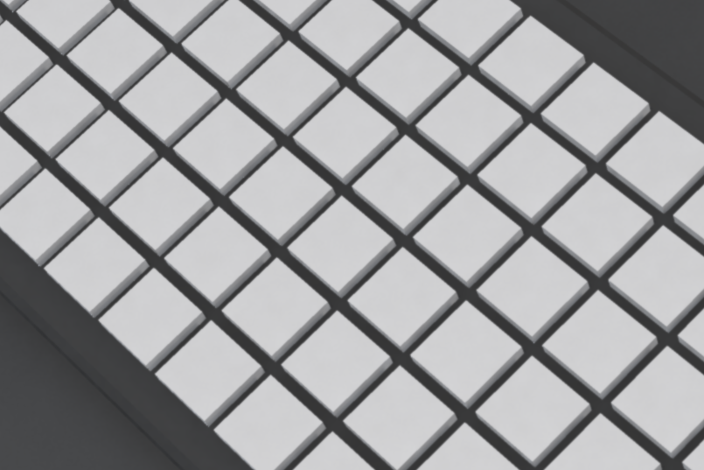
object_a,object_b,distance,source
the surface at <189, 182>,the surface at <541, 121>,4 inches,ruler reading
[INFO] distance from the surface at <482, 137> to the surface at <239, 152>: 2.8 inches
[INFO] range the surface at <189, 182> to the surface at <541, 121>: 4 inches
